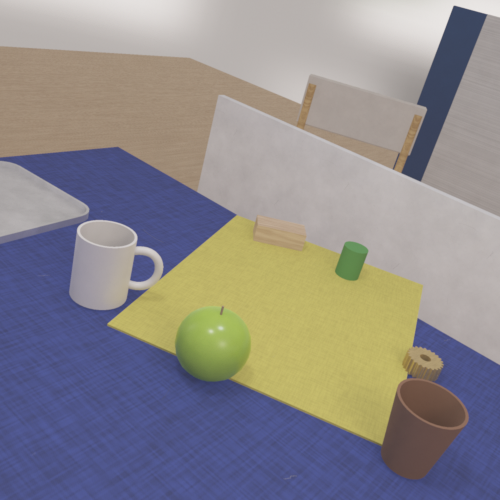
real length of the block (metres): 0.087
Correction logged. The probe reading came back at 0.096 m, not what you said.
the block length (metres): 0.096
